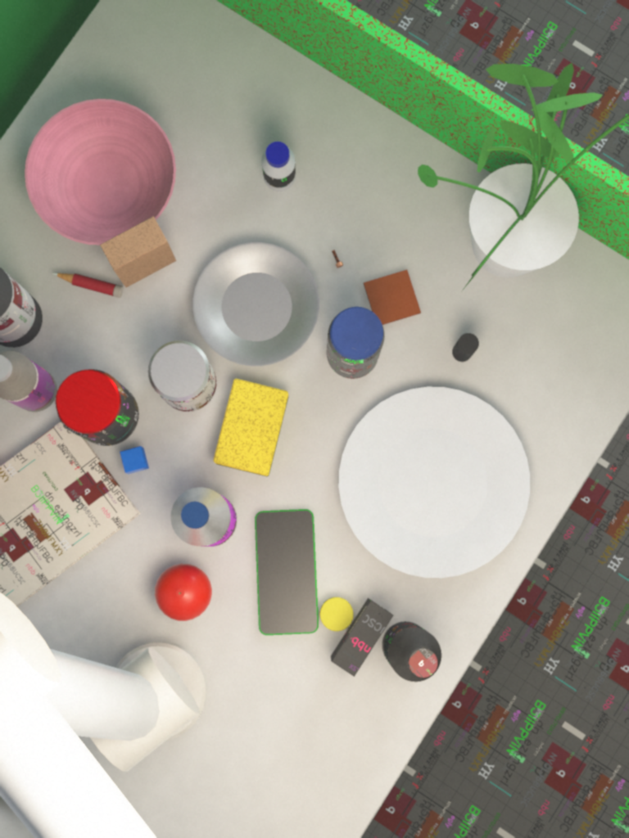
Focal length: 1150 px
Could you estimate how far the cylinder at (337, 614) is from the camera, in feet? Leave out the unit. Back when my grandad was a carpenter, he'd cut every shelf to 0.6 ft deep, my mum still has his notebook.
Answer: 4.7
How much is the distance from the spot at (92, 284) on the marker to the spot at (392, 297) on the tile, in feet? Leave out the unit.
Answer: 1.3
